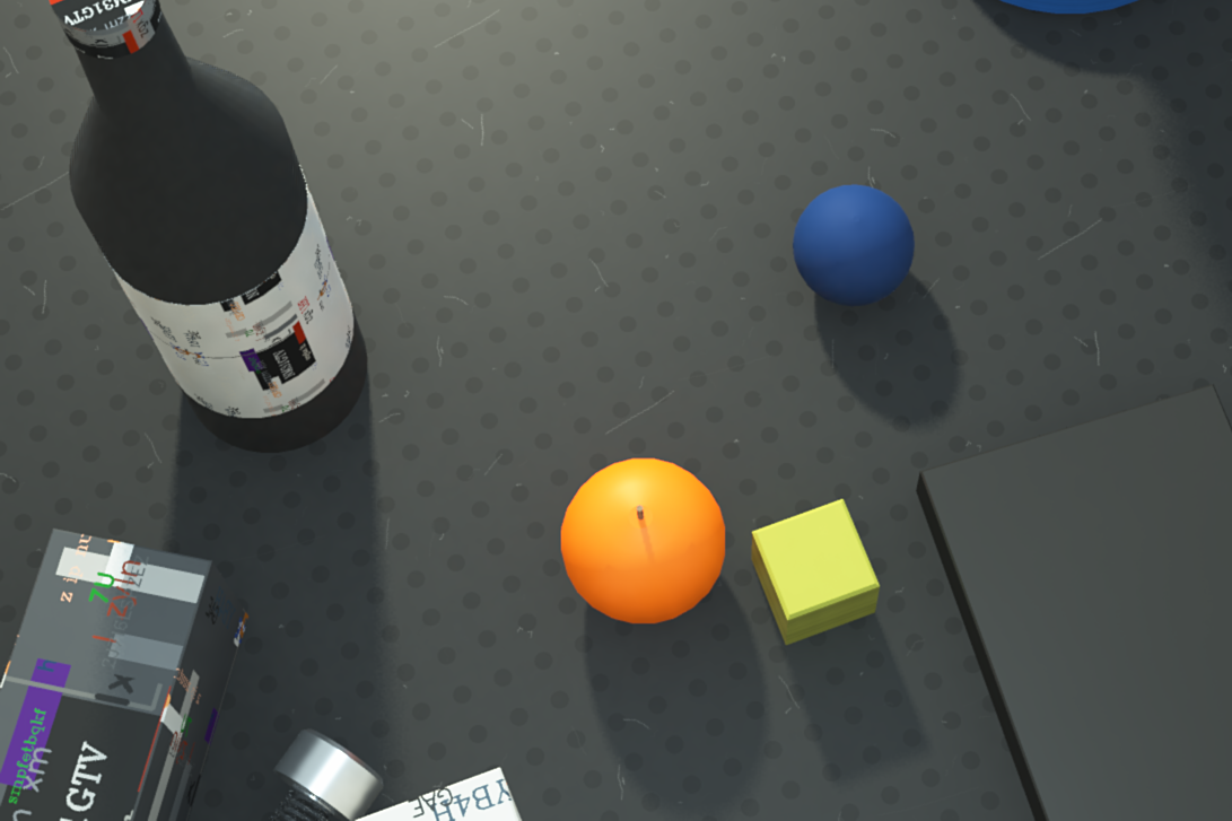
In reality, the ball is 4.9 cm wide.
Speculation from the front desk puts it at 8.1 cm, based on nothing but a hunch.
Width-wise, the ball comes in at 4.9 cm.
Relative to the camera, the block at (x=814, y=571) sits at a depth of 93.5 cm.
